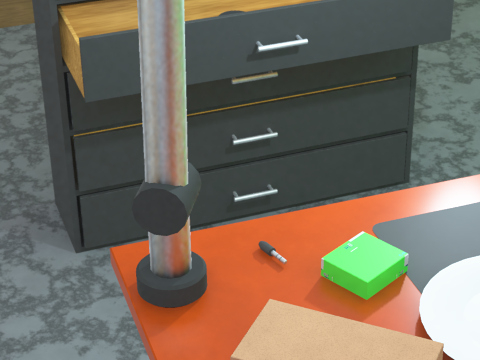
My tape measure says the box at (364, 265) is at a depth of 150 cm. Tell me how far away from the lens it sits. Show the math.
Depth = 150.0 cm (given)
There's nothing to calculate: the depth is 150.0 cm.
